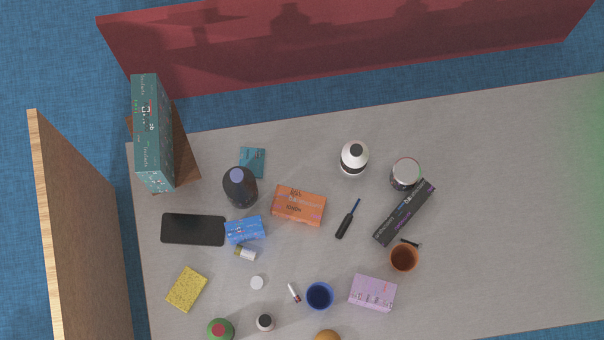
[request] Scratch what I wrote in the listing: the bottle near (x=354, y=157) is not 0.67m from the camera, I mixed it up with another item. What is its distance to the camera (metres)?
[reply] 3.05m
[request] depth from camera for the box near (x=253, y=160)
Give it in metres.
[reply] 3.18m
